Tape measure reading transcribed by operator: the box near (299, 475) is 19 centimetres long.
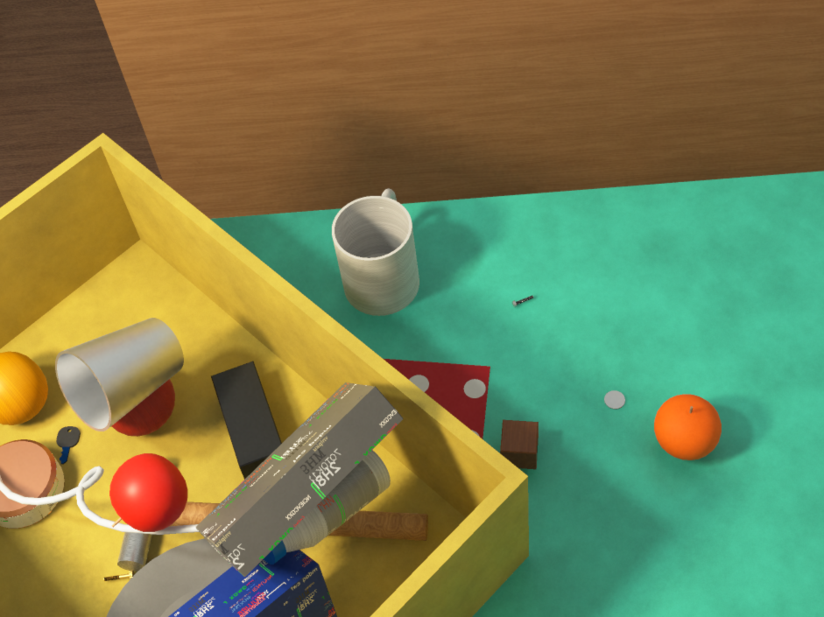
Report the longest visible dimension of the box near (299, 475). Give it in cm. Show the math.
Real size = 19.0 cm (given)
Answer: 19.0 cm
